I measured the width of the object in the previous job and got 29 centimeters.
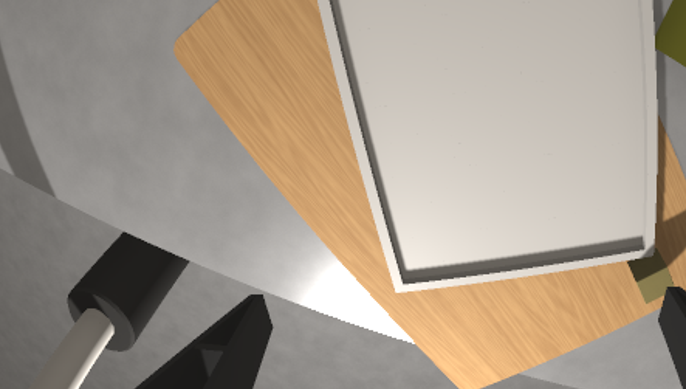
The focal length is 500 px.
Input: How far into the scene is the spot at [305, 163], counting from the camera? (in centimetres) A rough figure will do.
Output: 38 centimeters
